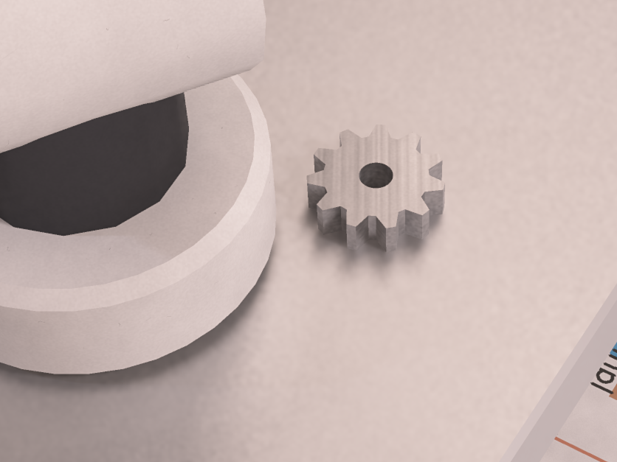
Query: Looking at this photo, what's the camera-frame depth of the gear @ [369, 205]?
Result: 18.8 inches
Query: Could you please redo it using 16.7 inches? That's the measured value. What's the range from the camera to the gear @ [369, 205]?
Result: 16.7 inches
